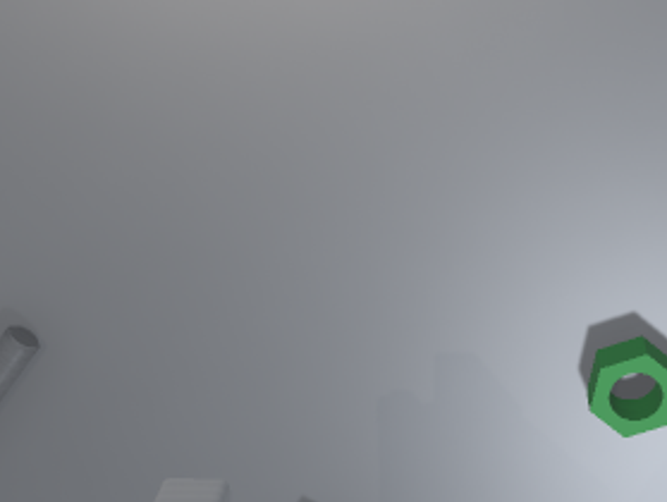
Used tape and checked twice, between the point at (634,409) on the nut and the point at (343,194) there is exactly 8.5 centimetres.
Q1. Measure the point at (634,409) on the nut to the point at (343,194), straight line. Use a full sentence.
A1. From the point at (634,409) on the nut to the point at (343,194) it is 8.5 centimetres.

